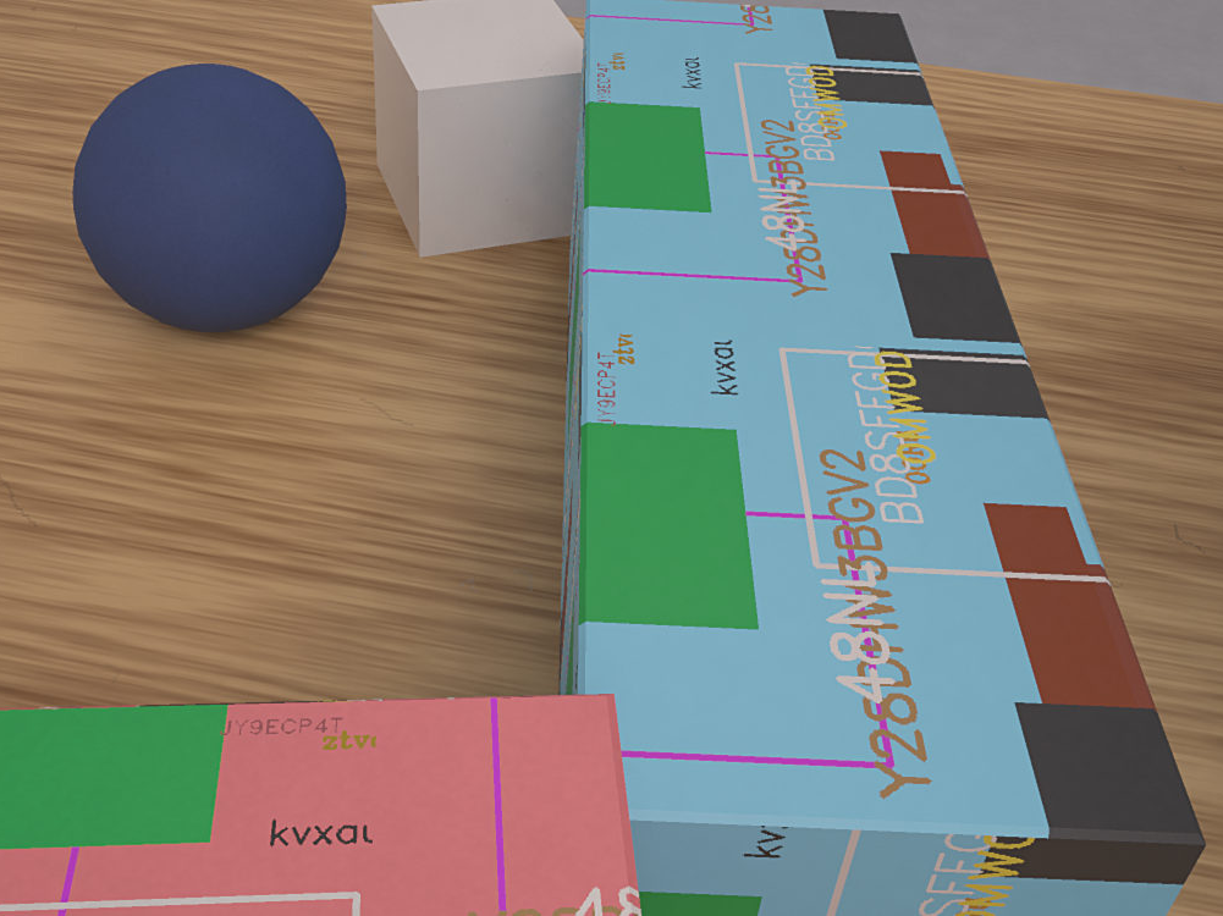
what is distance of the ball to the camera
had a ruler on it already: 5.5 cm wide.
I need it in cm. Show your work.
Physical size = 5.5 cm (your figure)
Endpoints: (72, 197), (346, 197)
Apparent size = 346 - 72 = 274 px
Focal length ≈ 1470 px
Depth = focal length · physical size / apparent size = 1470 · 5.5 / 274 = 29.5 cm
